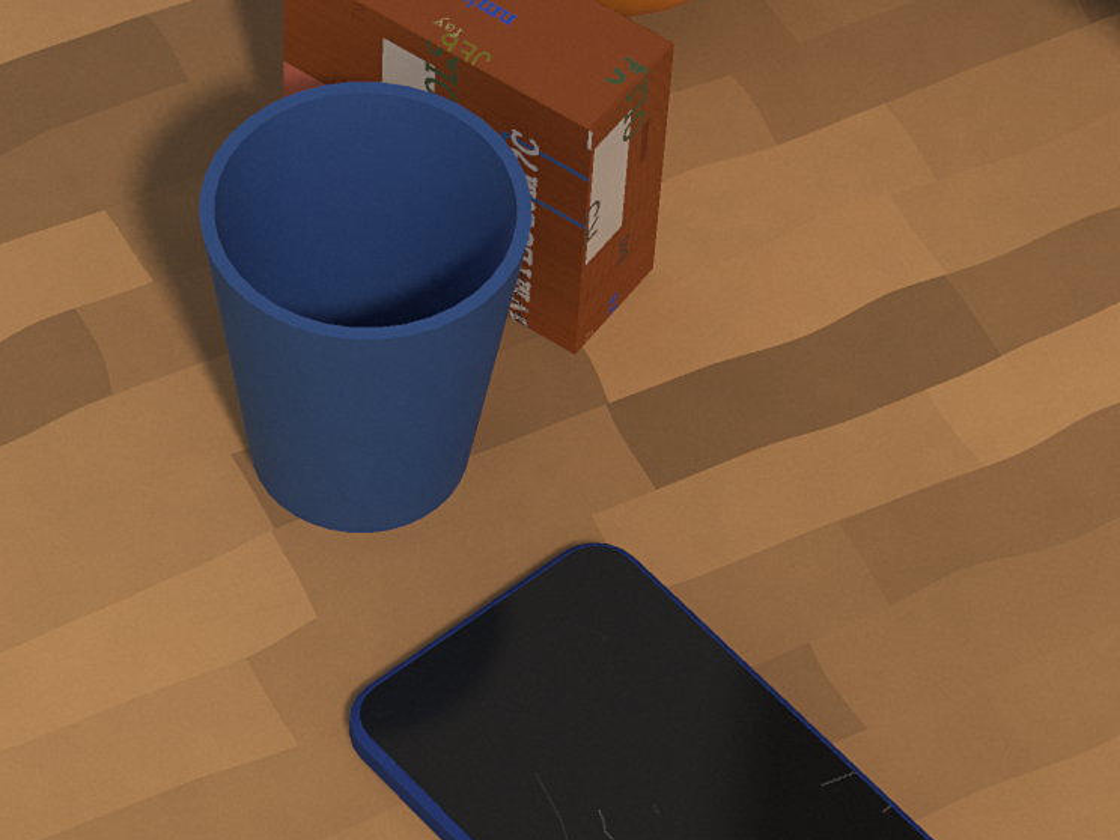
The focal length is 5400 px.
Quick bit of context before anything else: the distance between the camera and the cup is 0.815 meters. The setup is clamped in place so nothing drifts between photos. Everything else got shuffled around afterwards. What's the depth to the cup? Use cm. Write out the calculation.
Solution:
Depth = 81.5 cm (your figure)
So the depth is 81.5 cm.
